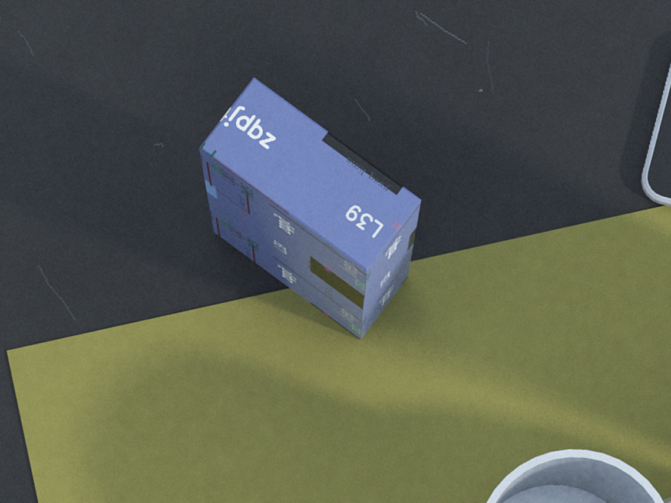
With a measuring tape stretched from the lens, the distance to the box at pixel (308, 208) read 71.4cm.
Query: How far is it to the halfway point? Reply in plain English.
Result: It works out to 35.7cm.
